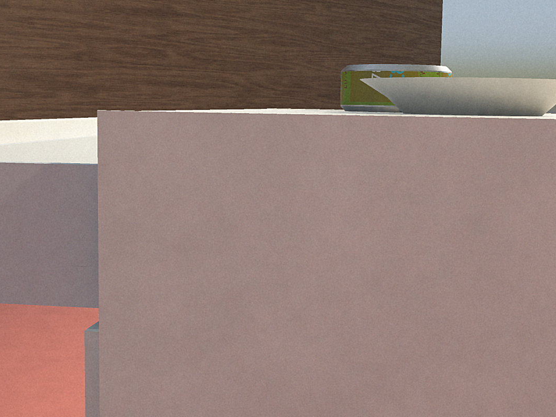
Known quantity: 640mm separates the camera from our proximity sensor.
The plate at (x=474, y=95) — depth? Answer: The plate at (x=474, y=95) is at a depth of 505mm.
